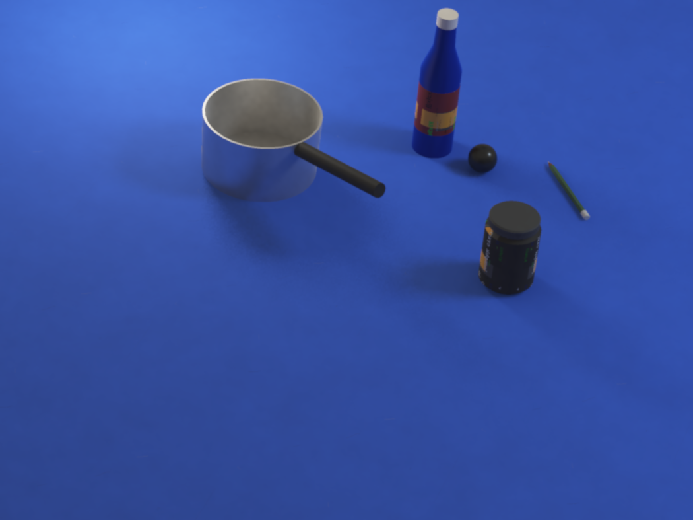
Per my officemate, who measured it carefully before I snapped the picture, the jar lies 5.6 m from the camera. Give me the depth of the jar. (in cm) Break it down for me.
Depth = 560.0 cm (from the question)
Answer: 560.0 cm
